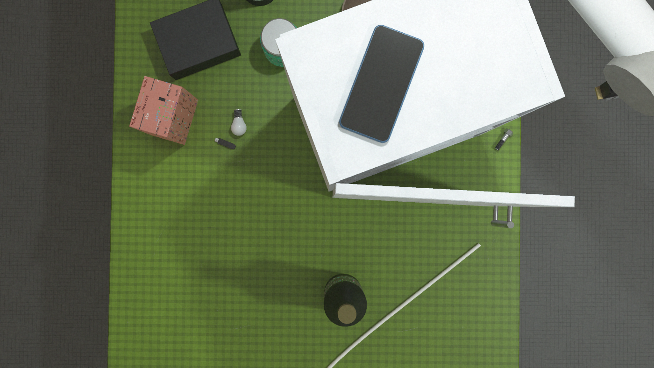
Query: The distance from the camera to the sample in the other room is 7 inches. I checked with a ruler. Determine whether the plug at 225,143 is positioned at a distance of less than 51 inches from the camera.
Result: No.
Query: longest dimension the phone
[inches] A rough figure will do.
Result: 6
